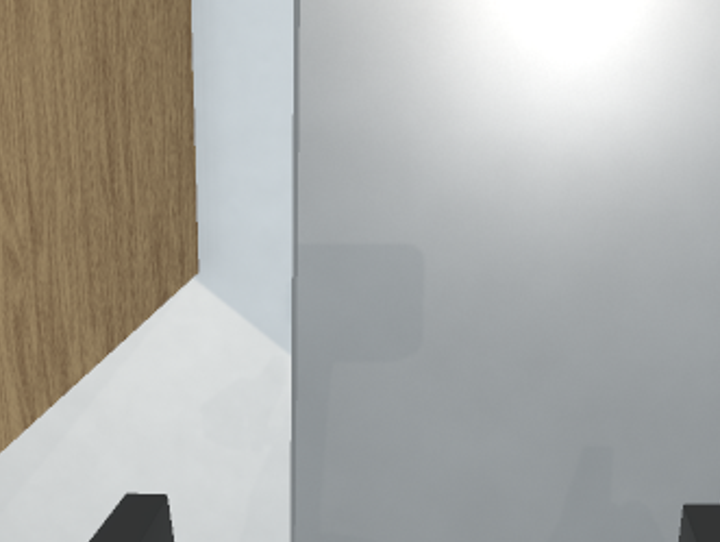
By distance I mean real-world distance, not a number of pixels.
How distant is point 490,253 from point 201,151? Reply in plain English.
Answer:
Approximately 98.8 centimeters.
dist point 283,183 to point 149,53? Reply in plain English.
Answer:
Looks like 26.9 centimeters.
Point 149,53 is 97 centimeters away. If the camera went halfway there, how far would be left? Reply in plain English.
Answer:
That would be 48.5 centimeters.
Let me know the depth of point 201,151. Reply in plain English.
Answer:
115.8 centimeters.
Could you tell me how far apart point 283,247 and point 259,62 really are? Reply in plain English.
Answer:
26.7 centimeters
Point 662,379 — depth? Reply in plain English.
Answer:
22.5 centimeters.
